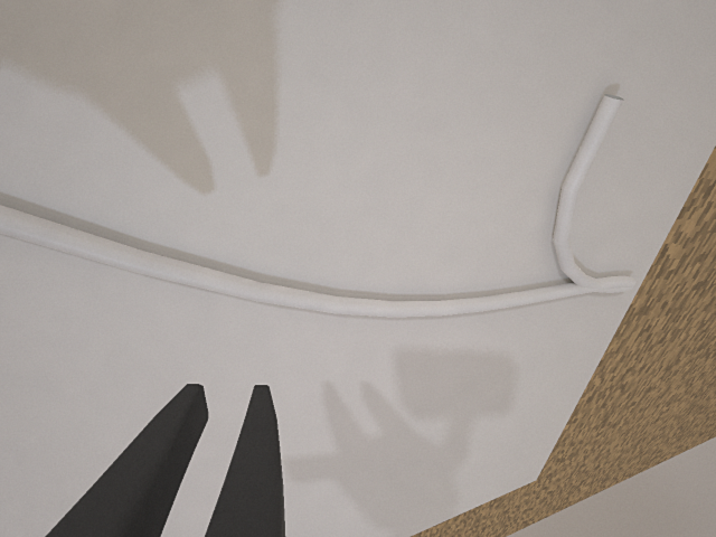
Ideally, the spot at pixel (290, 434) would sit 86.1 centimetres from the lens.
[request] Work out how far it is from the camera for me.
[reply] 21.4 centimetres
